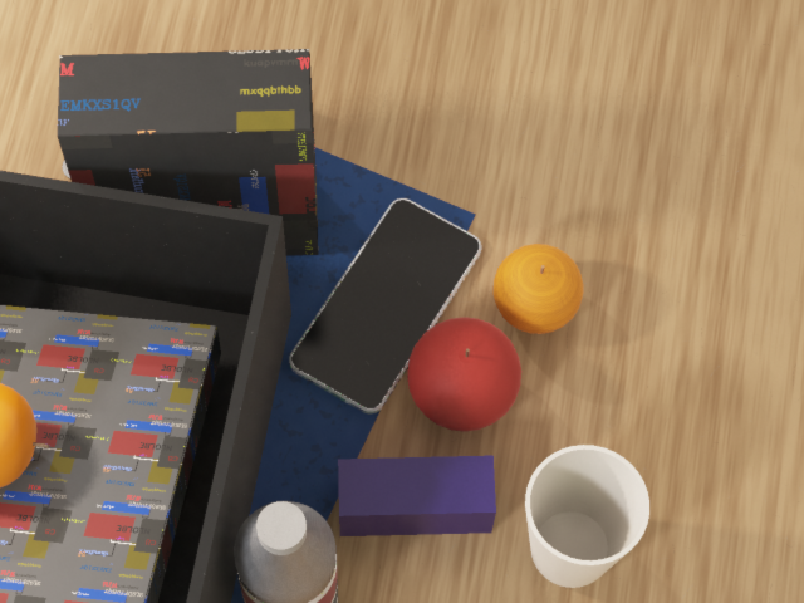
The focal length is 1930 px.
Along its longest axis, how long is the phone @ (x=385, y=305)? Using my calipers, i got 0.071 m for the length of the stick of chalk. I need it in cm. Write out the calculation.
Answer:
Distance from the camera ~ 141.3 cm
Edges: (329, 391), (441, 217)
Size in the image = sqrt((441 - 329)**2 + (391 - 217)**2) = 207 px
Physical size = distance from the camera * size in the image / focal length = 141.3 * 207 / 1930 = 15.2 cm
